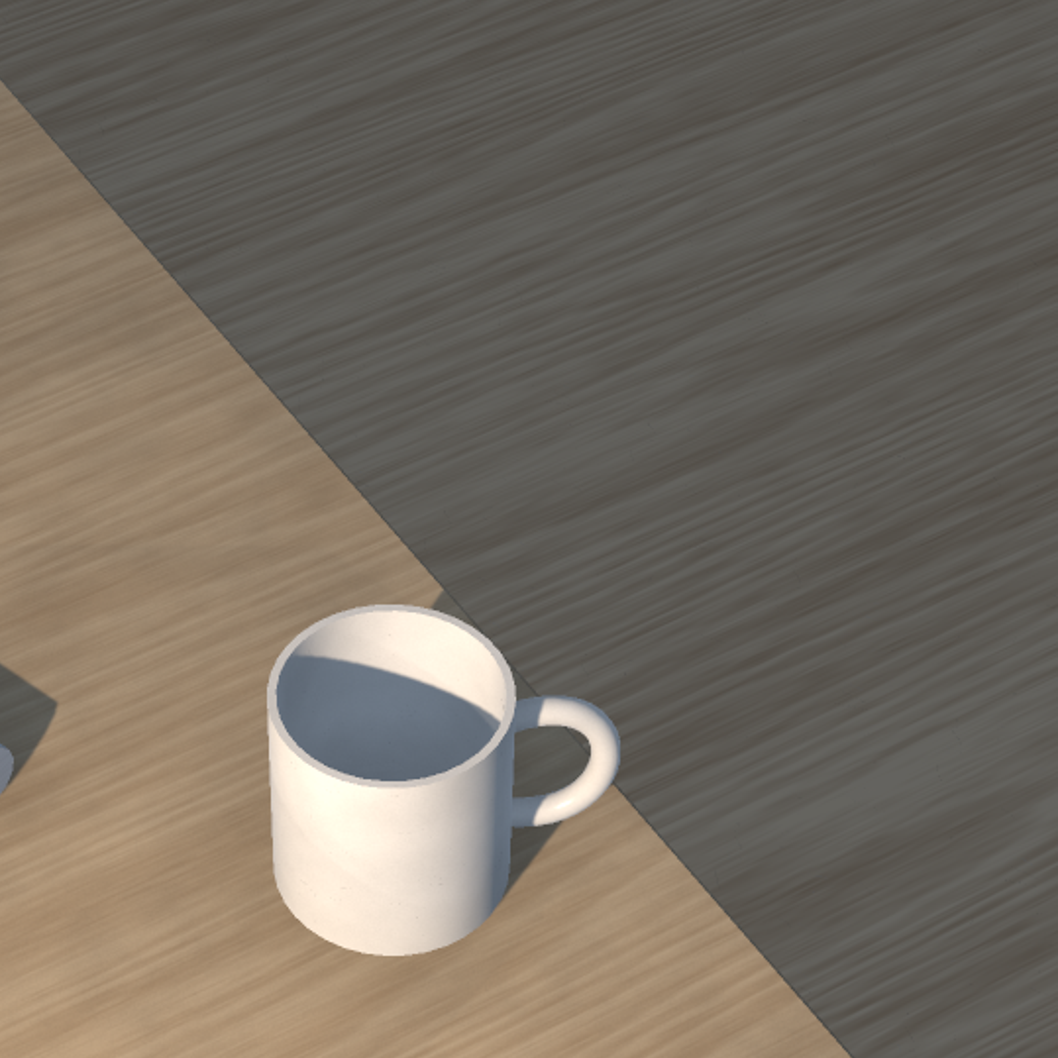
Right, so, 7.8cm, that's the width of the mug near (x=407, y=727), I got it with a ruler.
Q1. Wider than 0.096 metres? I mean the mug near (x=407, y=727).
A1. Nope

